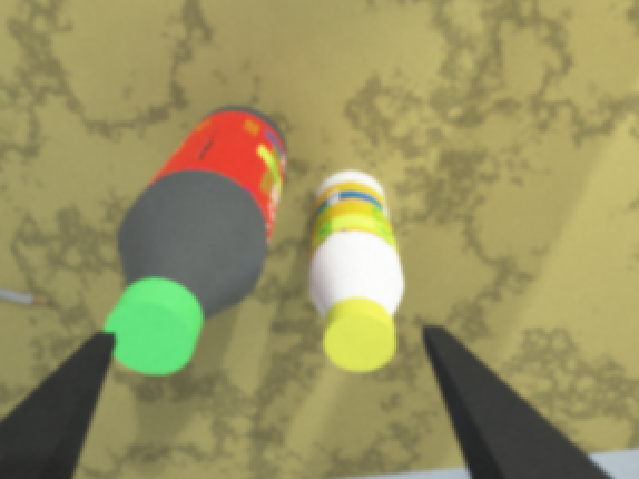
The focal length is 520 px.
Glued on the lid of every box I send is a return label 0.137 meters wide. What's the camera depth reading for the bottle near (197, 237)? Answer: Depth: 0.195 meters.
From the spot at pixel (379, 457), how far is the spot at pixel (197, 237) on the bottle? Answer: 0.337 meters or so.
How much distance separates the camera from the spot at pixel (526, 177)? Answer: The spot at pixel (526, 177) sits about 0.337 meters away.
